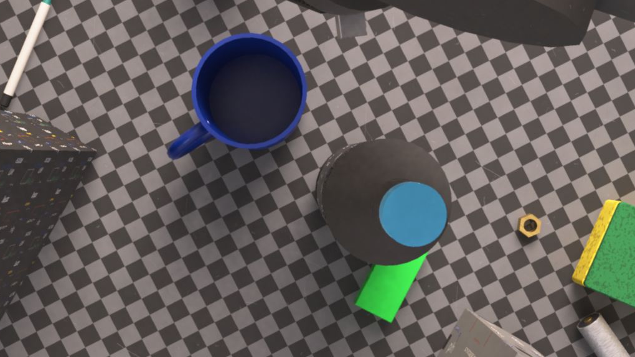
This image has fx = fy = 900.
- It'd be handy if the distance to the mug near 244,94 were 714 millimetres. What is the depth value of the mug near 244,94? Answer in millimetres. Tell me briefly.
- The z-distance from the camera to the mug near 244,94 is 715 mm.
